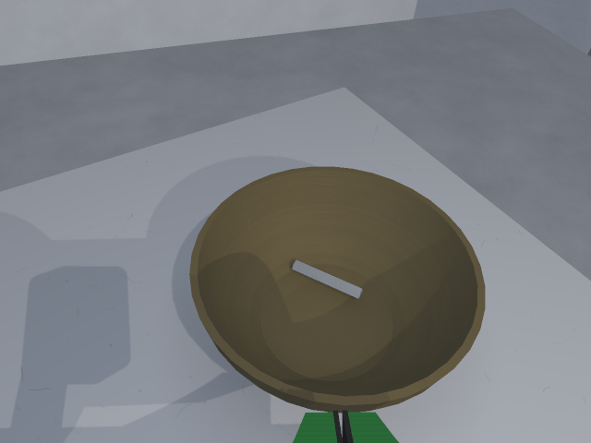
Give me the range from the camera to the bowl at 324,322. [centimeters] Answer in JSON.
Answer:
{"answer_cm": 22}
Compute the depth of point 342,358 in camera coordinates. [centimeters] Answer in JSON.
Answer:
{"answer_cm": 20.8}
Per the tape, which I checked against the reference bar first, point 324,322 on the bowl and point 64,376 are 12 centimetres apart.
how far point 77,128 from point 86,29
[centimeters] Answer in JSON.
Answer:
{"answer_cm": 31.8}
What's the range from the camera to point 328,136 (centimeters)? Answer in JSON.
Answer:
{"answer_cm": 33.3}
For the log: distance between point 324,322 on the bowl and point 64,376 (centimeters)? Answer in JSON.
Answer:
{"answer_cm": 12}
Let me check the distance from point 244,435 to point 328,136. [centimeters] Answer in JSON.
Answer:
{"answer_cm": 21.4}
